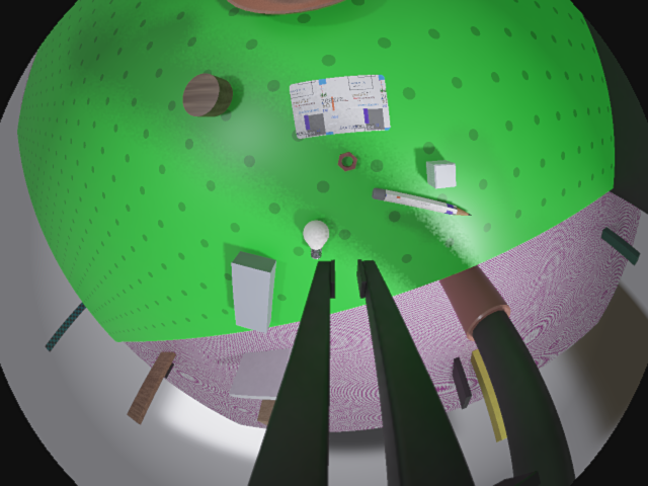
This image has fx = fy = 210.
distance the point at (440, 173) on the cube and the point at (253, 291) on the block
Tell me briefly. roughly 0.235 m
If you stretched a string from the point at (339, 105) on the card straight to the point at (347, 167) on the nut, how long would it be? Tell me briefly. Roughly 0.058 m in a straight line.
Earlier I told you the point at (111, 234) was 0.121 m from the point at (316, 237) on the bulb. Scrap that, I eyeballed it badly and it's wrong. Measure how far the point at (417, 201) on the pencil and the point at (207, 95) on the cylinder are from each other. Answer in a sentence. That's roughly 0.221 m.
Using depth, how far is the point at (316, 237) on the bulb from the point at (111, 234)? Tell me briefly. Estimated: 0.385 m.
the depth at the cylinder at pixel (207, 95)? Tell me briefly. Depth: 0.139 m.
